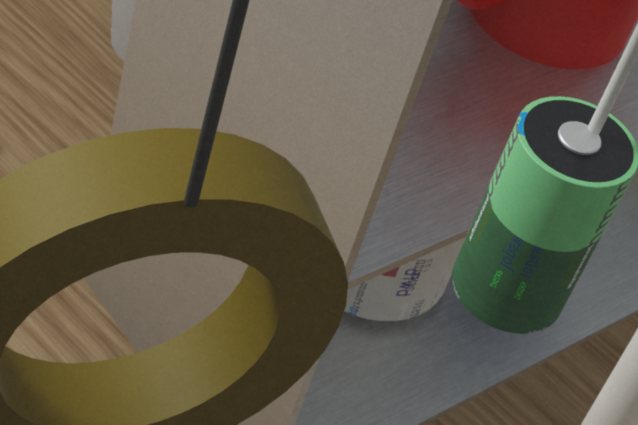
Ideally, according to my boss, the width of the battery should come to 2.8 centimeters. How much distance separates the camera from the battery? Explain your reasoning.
True span ~ 3.2 cm
Edge pixels: (488, 188), (597, 242)
Span in pixels = sqrt((597 - 488)**2 + (242 - 188)**2) = 122 px
Focal length ~ 1540 px
Depth = focal length * true span / span in pixels = 1540 * 3.2 / 122 = 40.4 cm
